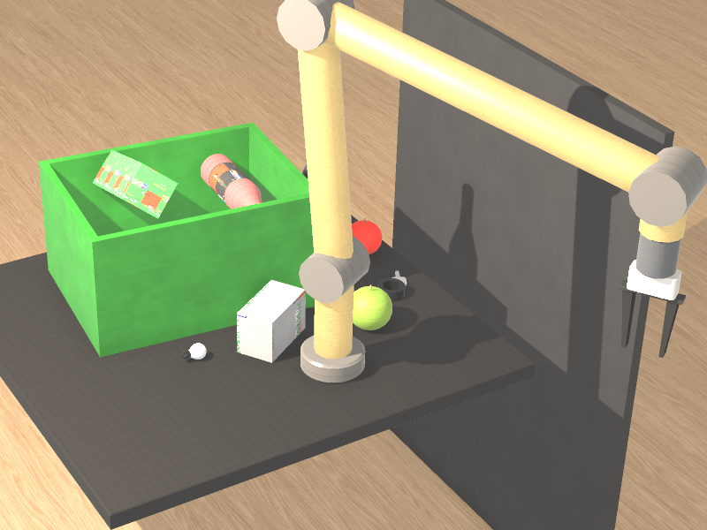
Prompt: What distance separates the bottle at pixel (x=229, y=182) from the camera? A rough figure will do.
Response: 9 feet

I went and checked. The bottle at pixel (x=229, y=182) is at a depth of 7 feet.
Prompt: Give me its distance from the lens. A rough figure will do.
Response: 7 feet

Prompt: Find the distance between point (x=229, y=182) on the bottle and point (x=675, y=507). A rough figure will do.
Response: 3 feet

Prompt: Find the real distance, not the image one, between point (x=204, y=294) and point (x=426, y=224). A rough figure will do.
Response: 2 feet

